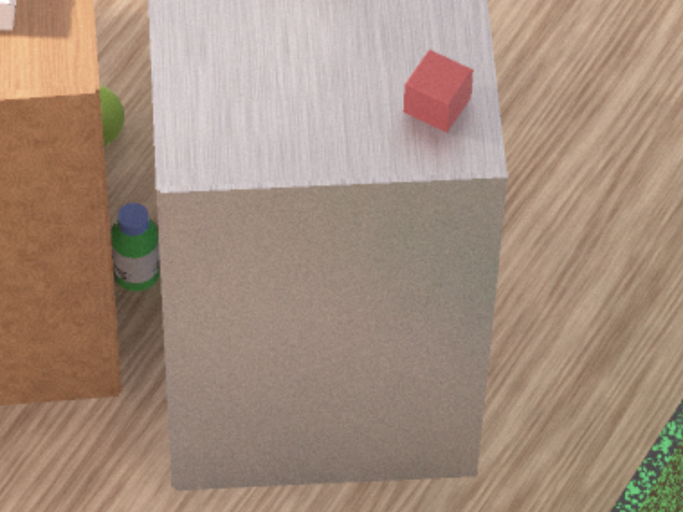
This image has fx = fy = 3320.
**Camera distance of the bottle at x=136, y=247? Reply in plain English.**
The bottle at x=136, y=247 sits 3.21 m from the camera.

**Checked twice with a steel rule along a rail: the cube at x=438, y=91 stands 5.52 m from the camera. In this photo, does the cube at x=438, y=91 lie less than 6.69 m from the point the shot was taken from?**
yes

